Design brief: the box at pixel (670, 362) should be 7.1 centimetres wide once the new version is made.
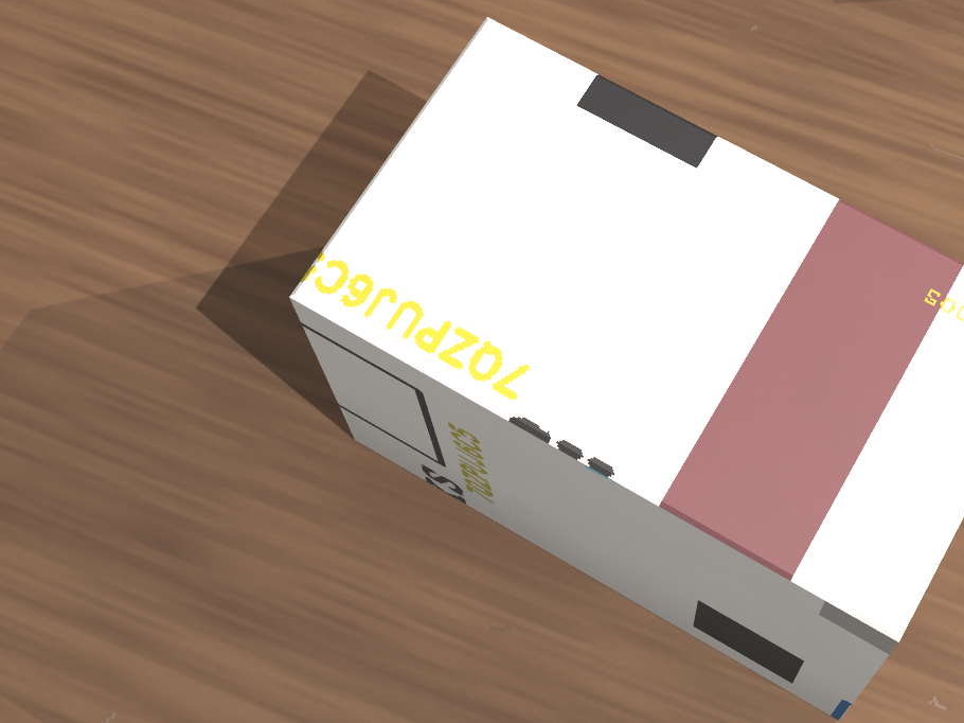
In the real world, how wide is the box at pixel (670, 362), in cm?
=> 11.4 centimetres
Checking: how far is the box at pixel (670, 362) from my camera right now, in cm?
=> 29.7 centimetres
